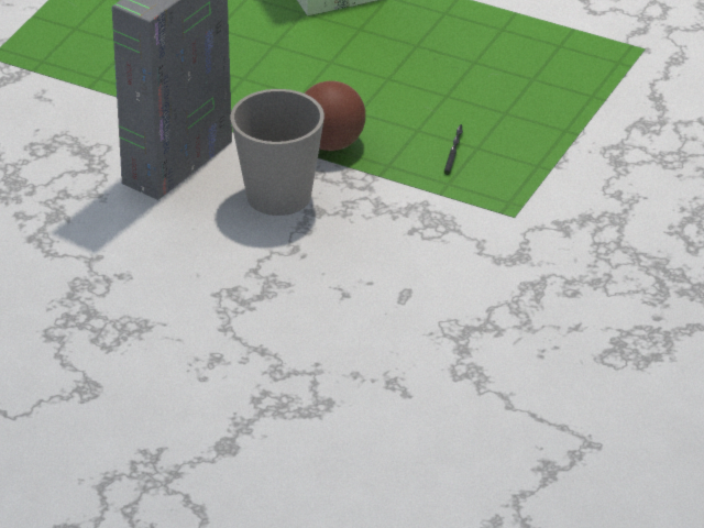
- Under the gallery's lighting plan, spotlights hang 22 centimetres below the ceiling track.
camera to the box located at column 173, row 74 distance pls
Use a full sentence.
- The distance from the camera to the box located at column 173, row 74 is 282 centimetres.
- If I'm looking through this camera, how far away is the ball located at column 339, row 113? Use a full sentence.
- The z-distance from the camera to the ball located at column 339, row 113 is 289 centimetres.
